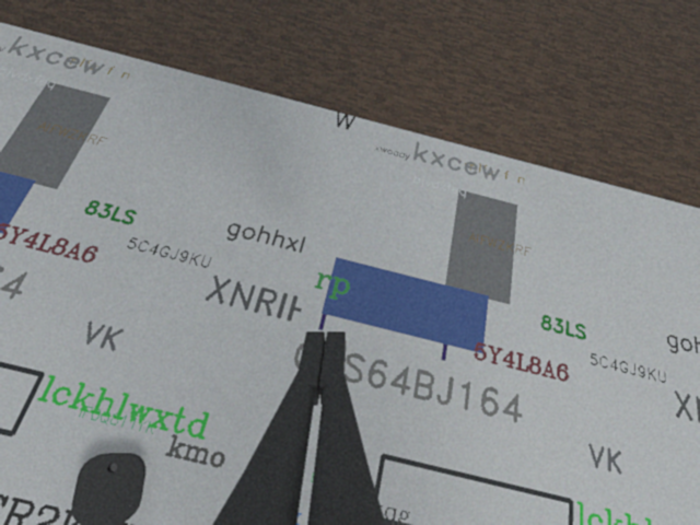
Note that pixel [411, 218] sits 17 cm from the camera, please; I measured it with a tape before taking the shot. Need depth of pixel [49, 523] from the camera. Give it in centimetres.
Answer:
11.9 centimetres
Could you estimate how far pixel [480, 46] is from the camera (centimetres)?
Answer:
112.7 centimetres
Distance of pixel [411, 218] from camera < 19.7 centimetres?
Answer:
yes
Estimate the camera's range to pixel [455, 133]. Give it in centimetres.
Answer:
100.7 centimetres
